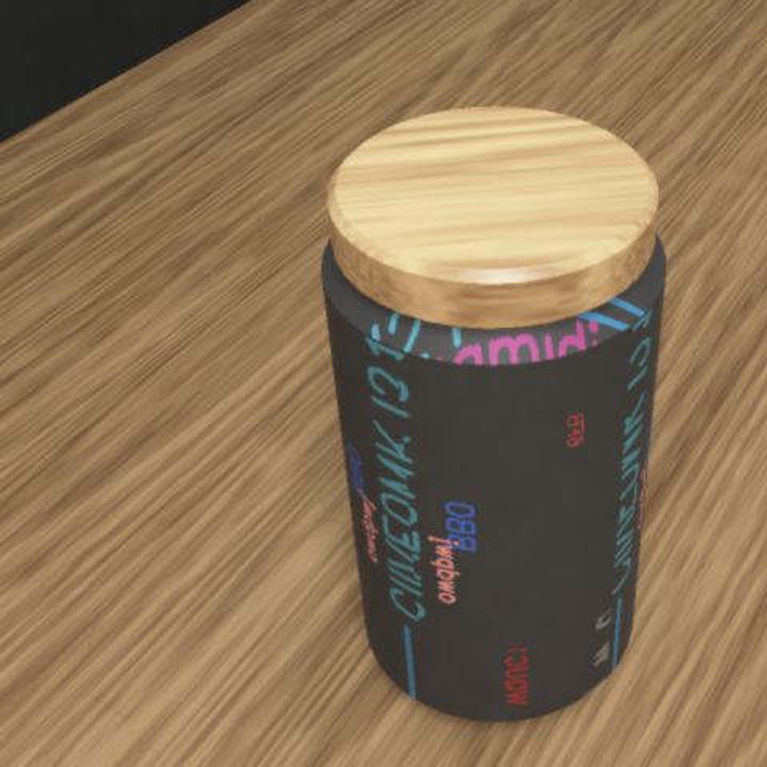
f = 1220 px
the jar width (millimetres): 74
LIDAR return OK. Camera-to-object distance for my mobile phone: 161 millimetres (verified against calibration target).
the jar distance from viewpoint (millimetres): 256
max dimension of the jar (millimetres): 160
